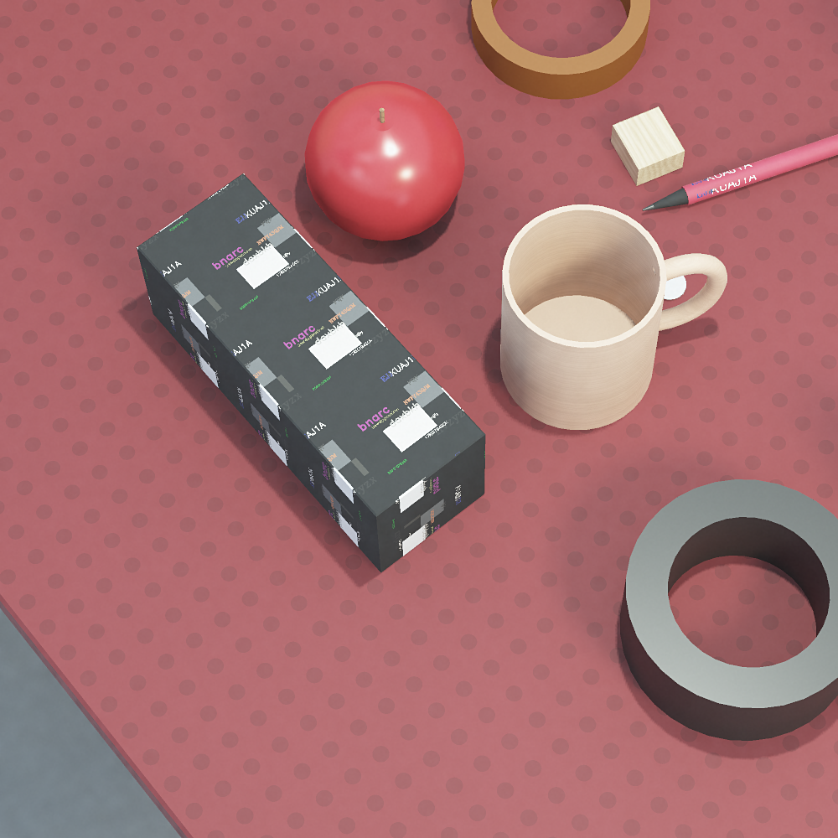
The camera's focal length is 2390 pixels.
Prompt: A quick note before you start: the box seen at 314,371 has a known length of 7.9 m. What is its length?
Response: Roughly 7.9 in. The 7.9 m figure must have the wrong number or unit.

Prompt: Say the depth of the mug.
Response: 48.8 in

